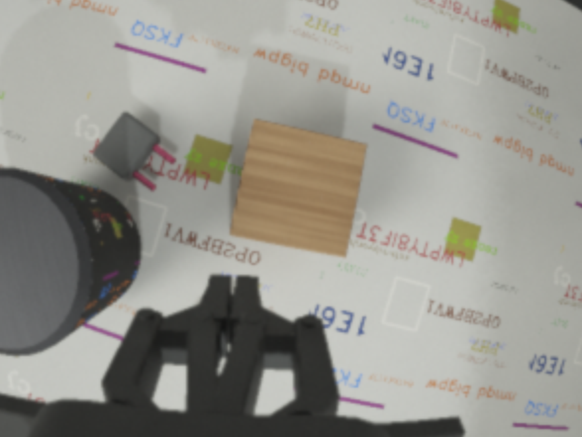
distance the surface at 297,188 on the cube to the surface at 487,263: 15.5 centimeters
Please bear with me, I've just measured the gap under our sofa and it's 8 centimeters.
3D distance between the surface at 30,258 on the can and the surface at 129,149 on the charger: 10.9 centimeters
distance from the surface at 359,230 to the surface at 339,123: 6.6 centimeters
